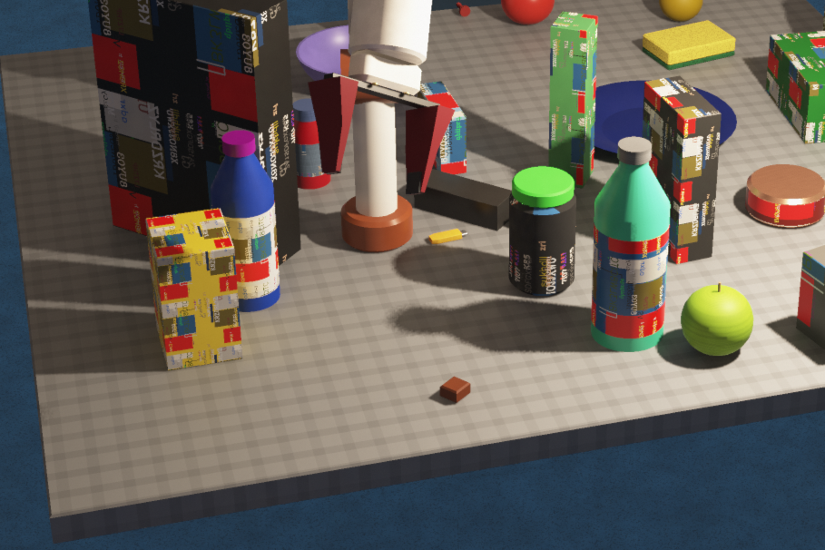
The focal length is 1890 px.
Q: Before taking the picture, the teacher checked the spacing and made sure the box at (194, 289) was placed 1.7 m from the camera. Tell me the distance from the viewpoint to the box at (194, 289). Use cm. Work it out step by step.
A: Distance = 170.0 cm (given)
So the depth is 170.0 cm.
